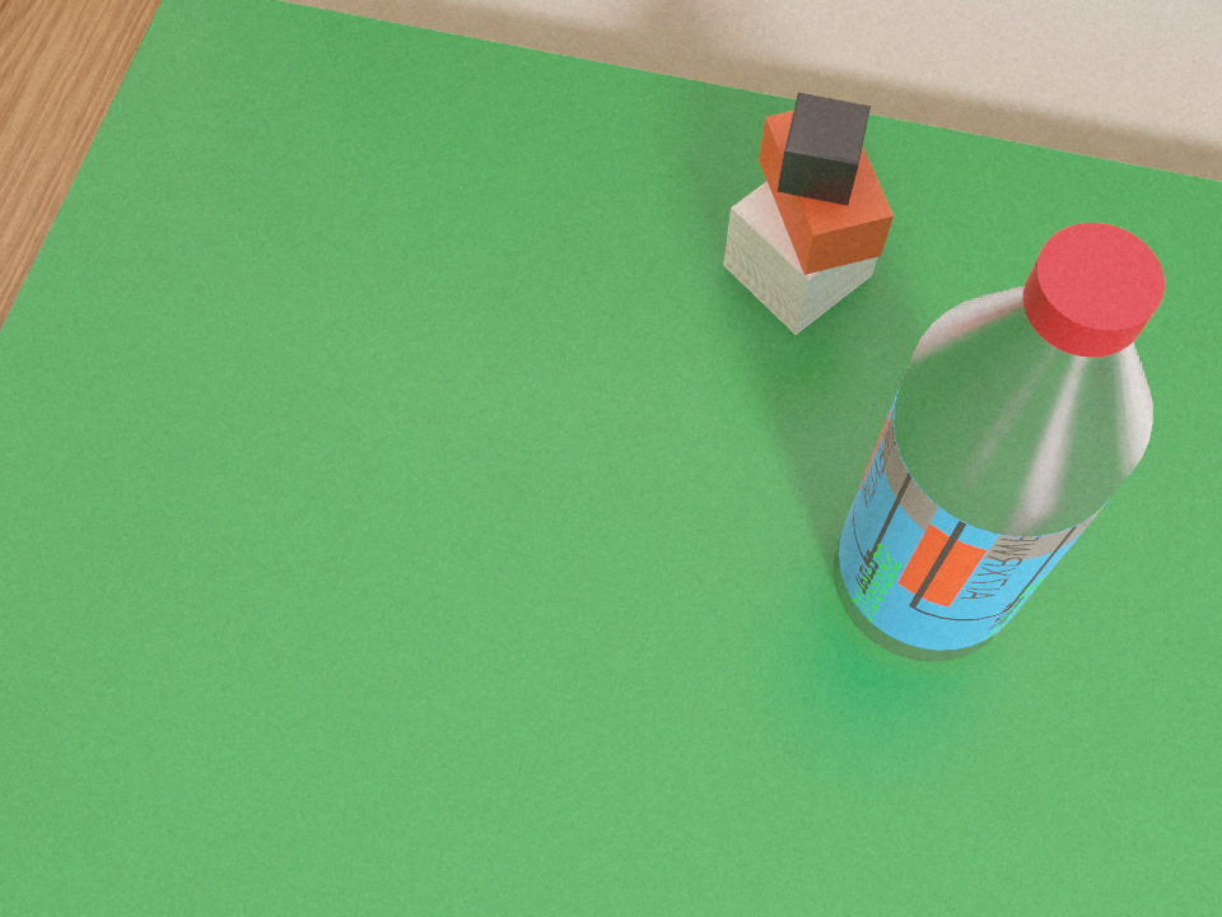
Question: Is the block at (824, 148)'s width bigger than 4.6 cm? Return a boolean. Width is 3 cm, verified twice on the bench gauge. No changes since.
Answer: false

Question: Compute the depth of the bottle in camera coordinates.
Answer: about 43.4 cm

